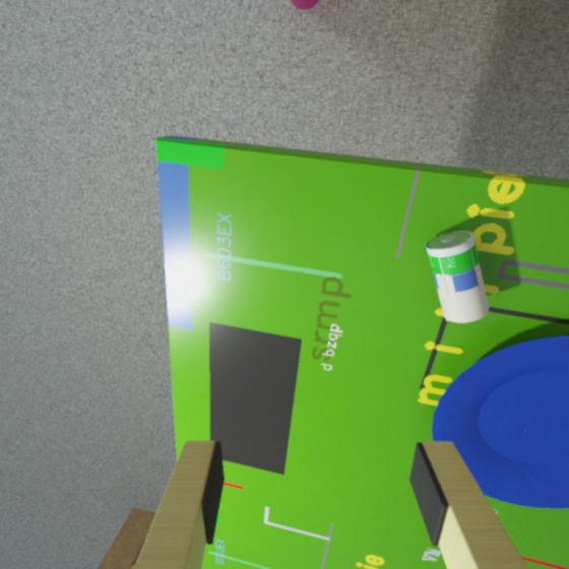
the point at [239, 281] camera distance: 26.5 cm
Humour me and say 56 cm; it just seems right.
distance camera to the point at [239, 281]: 26.5 cm
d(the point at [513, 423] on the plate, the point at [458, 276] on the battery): 14.1 cm
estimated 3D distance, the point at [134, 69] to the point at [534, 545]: 136.3 cm
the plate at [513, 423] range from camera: 26.5 cm
